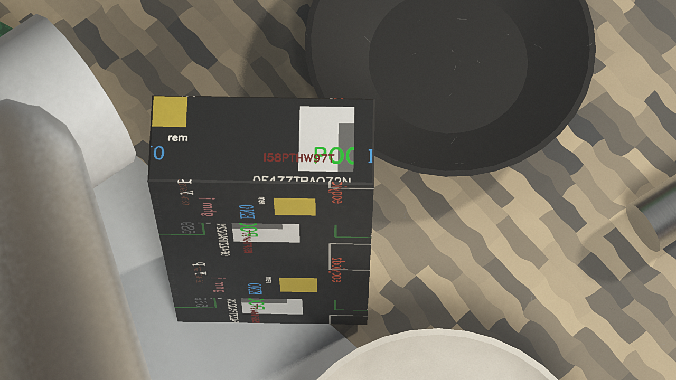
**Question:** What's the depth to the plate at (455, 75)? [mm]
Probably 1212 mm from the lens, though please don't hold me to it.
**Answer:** 1046 mm.

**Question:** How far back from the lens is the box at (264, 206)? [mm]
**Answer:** 858 mm.

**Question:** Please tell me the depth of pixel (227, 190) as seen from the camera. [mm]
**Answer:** 842 mm.

